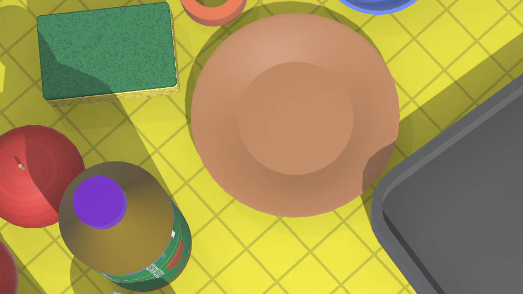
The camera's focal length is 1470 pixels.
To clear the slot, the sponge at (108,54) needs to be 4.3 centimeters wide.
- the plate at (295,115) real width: 15 centimeters
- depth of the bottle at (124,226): 88.2 centimeters
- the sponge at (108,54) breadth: 6.6 centimeters
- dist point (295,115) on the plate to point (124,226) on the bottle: 22.6 centimeters
